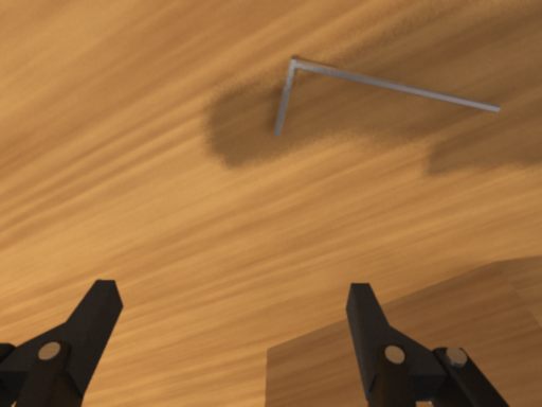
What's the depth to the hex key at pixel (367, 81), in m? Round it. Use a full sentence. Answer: Measured from the camera, the hex key at pixel (367, 81) is 0.13 m away.
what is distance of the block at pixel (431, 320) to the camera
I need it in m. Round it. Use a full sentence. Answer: The depth of the block at pixel (431, 320) is 0.18 m.
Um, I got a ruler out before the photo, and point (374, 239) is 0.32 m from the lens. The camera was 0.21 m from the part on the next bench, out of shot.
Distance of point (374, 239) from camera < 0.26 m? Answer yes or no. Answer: no
